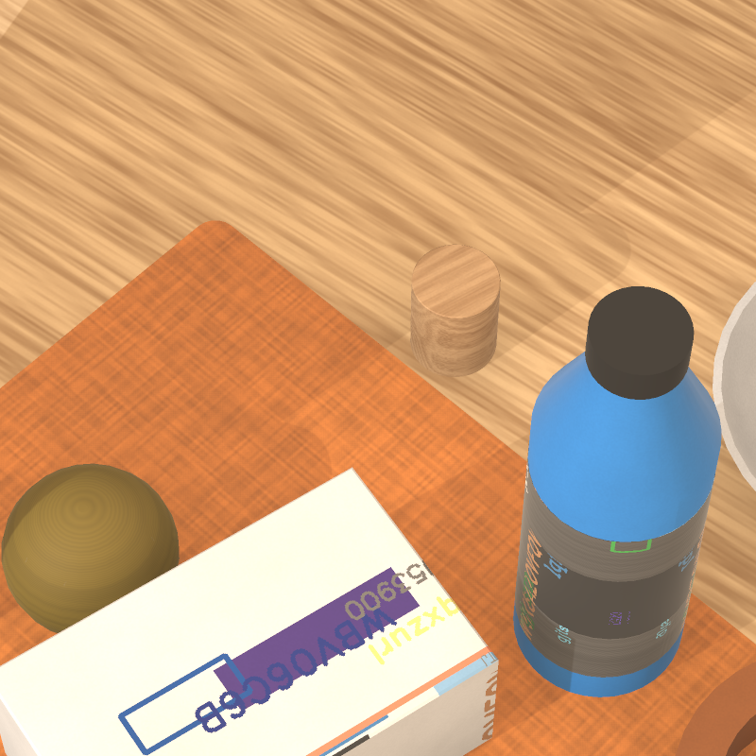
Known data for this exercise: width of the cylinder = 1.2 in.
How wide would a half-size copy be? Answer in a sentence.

That would be 0.6 in.

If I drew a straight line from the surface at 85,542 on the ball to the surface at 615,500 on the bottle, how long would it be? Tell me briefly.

Straight line: 7.2 in.

